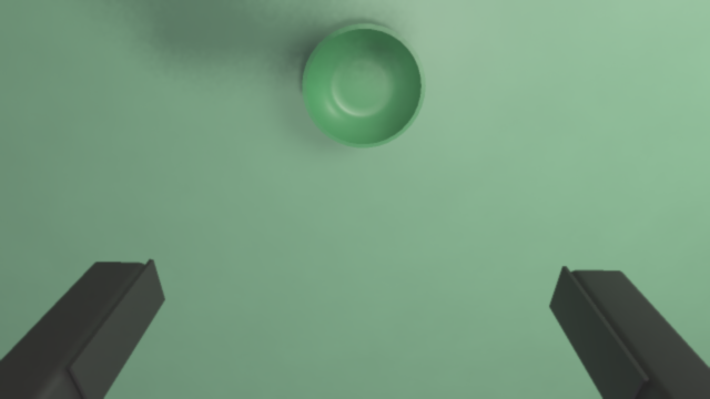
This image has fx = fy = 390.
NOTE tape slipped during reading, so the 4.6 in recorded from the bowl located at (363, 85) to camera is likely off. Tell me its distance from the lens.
11.4 in
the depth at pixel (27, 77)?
11.4 in
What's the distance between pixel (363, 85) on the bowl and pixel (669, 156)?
10.3 in
